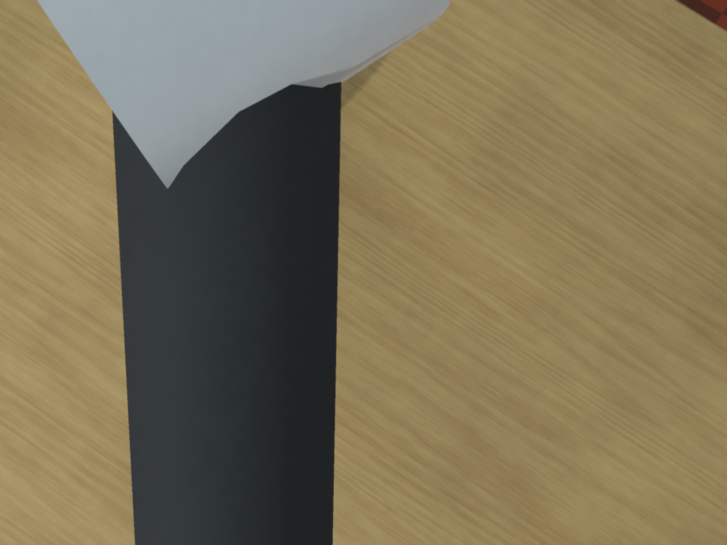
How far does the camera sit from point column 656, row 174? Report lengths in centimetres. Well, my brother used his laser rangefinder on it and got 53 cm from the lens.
53 cm
